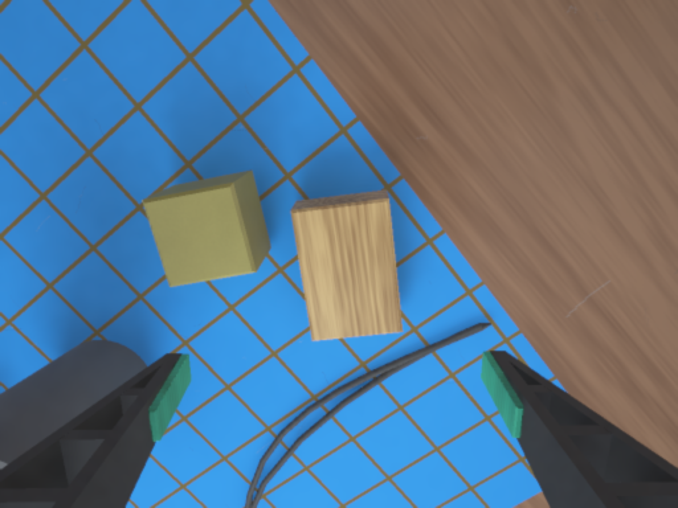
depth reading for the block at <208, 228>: 18.4 centimeters.
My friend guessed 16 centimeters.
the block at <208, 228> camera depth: 18.4 centimeters.
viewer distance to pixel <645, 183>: 20.7 centimeters.
